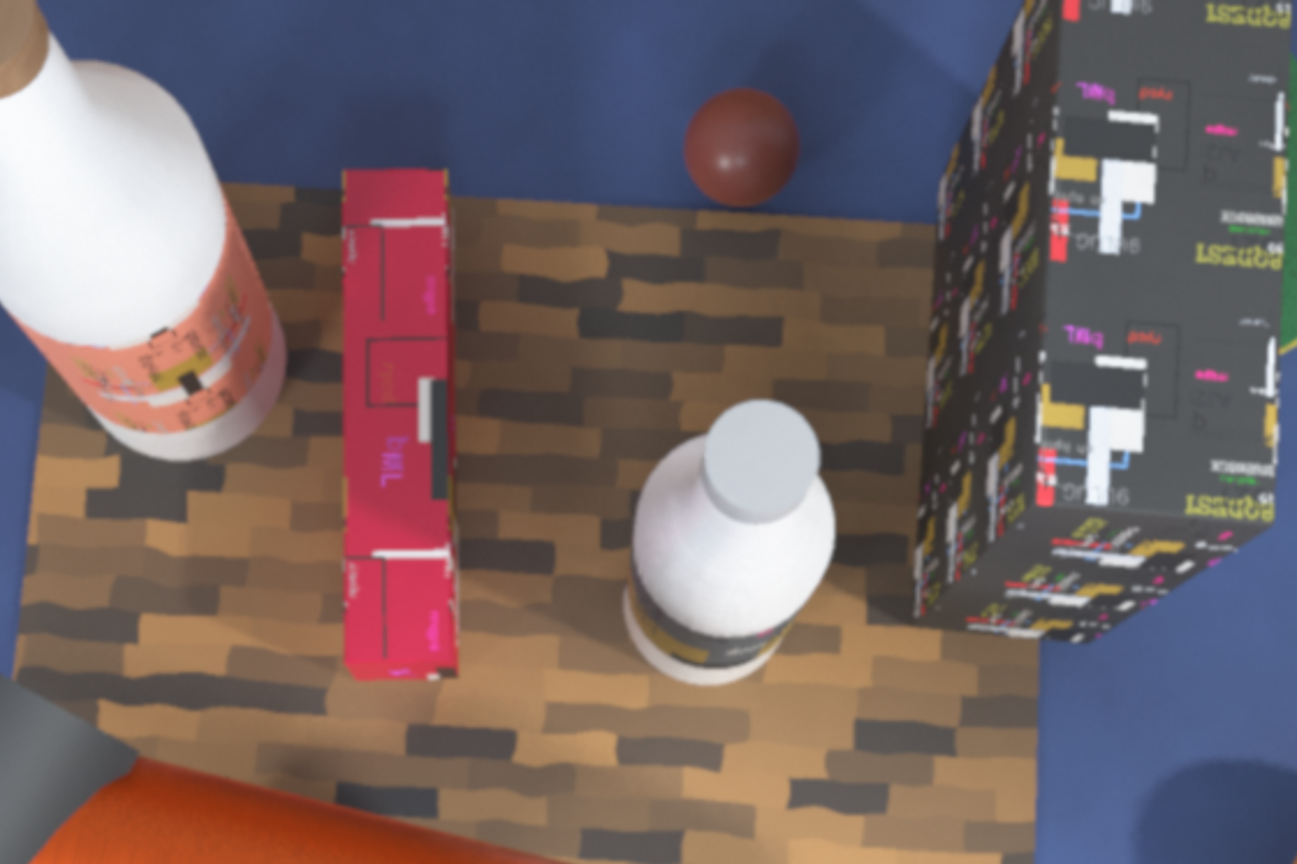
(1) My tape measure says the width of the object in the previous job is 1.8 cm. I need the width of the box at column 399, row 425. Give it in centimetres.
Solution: Around 3.9 cm
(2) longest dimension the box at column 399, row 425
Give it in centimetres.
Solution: Around 18.1 cm
